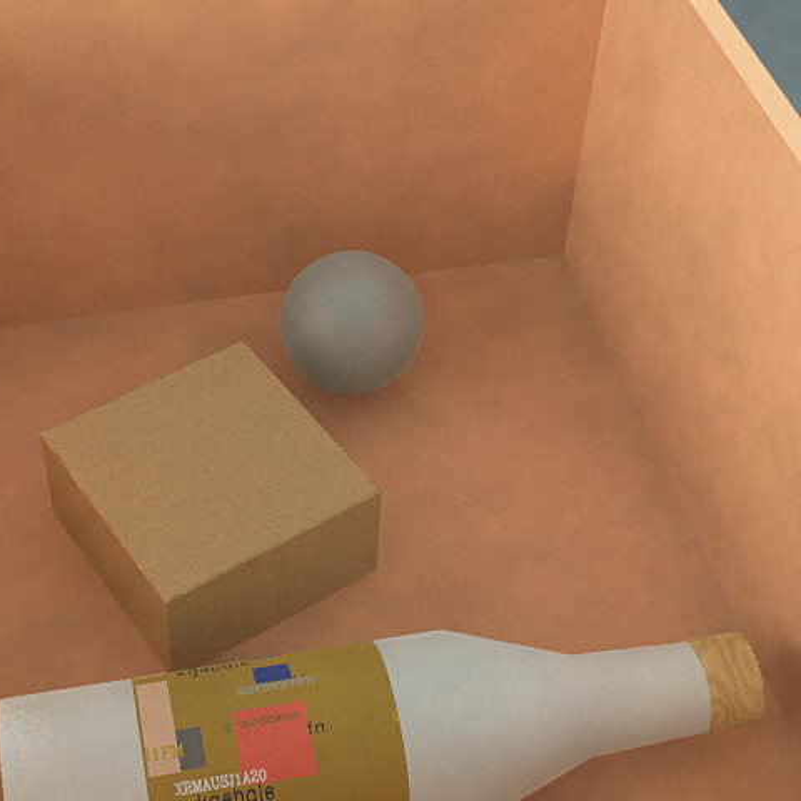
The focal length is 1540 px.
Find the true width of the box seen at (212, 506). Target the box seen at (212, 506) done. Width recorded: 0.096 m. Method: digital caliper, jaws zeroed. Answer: 0.096 m
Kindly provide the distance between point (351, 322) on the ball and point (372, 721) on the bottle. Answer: 0.179 m
